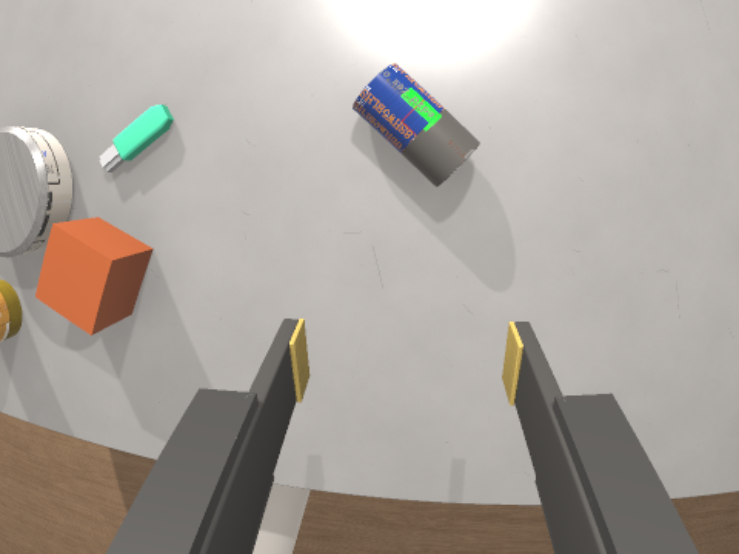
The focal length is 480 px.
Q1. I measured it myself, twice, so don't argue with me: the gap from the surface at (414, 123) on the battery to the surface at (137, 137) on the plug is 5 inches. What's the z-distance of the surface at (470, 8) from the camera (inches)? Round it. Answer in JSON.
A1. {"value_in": 7}

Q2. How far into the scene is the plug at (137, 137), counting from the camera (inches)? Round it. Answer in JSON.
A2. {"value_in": 8}

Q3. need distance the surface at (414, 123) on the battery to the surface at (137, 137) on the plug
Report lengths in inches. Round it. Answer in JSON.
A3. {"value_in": 5}

